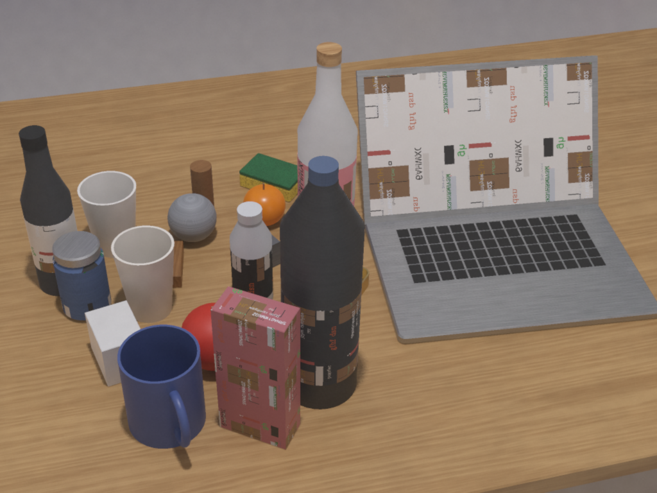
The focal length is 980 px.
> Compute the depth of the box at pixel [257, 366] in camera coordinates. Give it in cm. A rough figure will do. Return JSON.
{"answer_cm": 101}
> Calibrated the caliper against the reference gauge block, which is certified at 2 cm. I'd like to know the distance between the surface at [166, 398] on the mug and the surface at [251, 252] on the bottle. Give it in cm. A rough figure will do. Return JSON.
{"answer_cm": 23}
